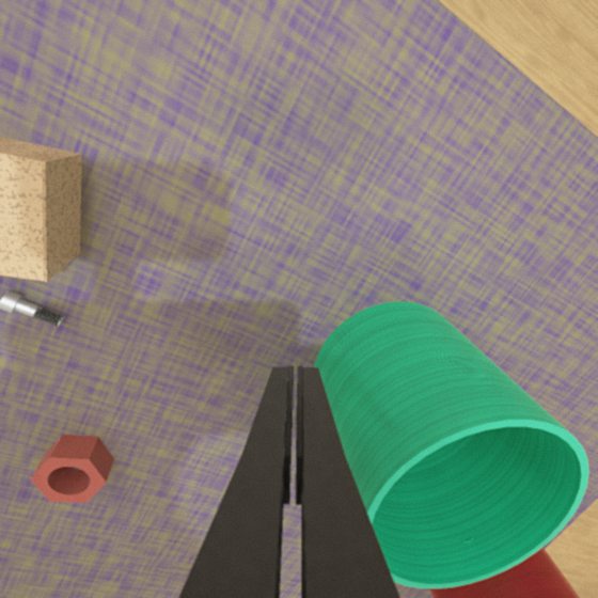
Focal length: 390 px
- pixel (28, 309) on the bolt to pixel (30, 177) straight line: 7.4 cm
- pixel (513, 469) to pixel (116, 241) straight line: 21.5 cm
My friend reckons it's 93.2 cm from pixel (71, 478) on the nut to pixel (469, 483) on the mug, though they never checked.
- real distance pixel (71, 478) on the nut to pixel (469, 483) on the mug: 21.8 cm
